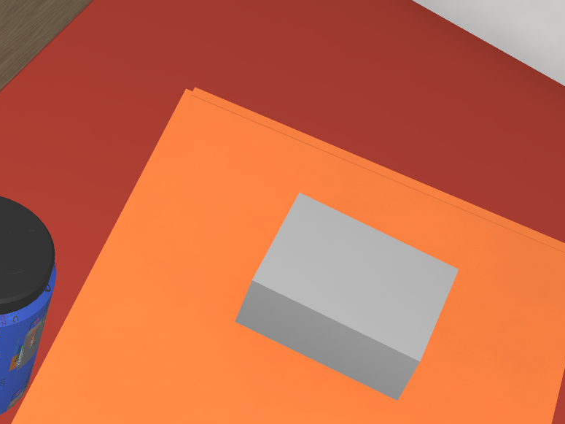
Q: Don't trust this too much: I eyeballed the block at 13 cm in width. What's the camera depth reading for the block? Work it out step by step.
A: Real size ≈ 7.7 cm
Opposite edges: (265, 256), (430, 336)
Size in pixels = sqrt((430 - 265)^2 + (336 - 256)^2) = 183 px
Focal length ≈ 1630 px
Depth = focal length * real size / size in pixels = 1630 * 7.7 / 183 = 68.6 cm
